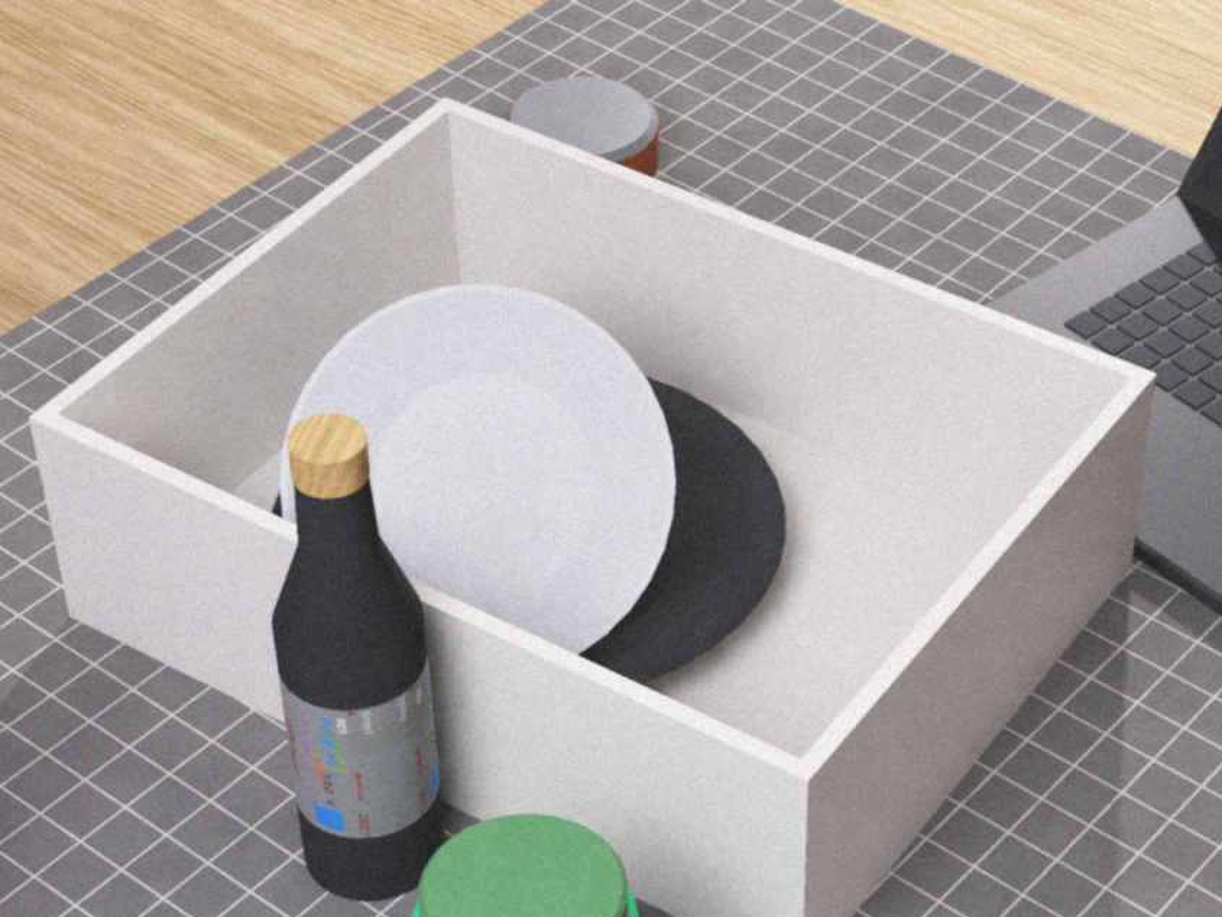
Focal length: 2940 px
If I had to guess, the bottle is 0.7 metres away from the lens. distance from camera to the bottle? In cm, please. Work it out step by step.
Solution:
Real size ≈ 5.8 cm
Endpoints: (278, 664), (425, 649)
Size in the image = √((425 − 278)² + (664 − 649)²) = 148 px
Distance from the camera = focal length × real size / size in the image = 2940 × 5.8 / 148 = 115.2 cm
